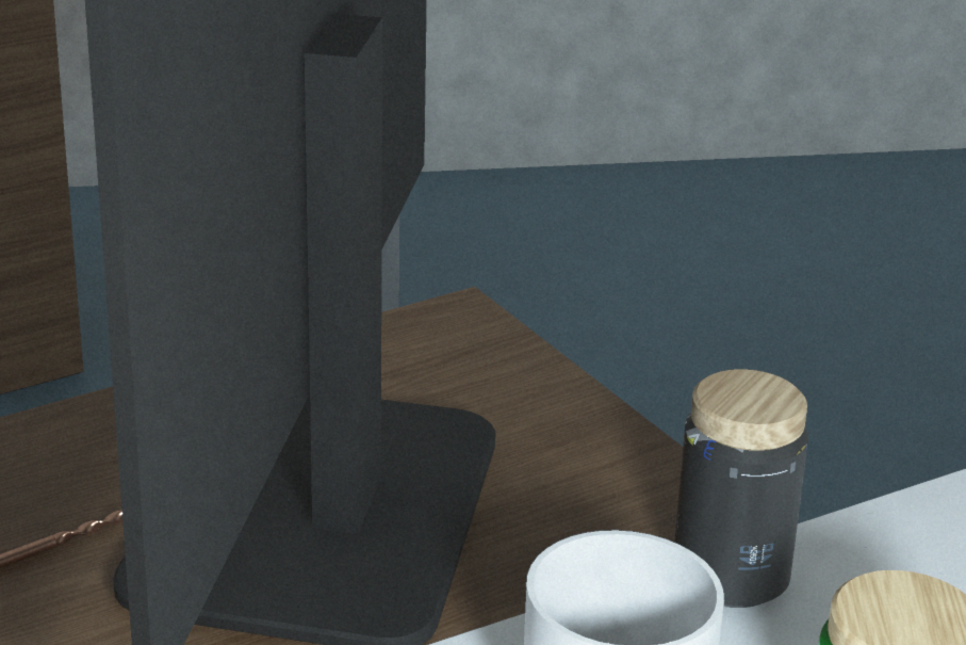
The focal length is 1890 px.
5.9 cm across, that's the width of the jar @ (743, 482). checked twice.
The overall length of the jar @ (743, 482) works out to 12.1 cm.
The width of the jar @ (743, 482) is 5.9 cm.
